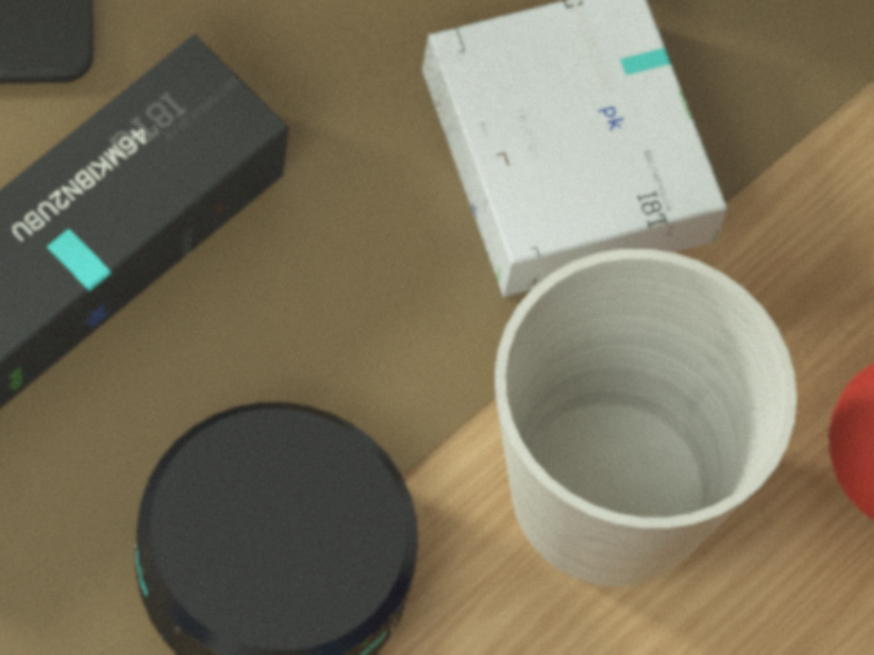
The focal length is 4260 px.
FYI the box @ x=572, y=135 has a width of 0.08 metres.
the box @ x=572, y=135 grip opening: 0.08 metres
